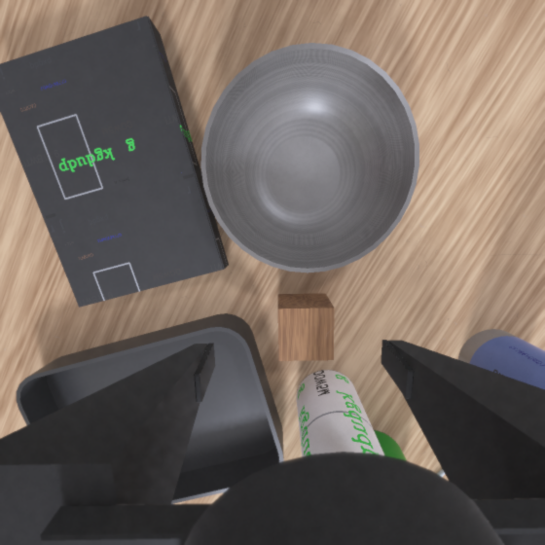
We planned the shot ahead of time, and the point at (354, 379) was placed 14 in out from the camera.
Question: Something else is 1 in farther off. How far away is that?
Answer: 15 in

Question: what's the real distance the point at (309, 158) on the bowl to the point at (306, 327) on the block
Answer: 6.8 in

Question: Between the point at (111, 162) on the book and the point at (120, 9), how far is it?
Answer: 5.9 in

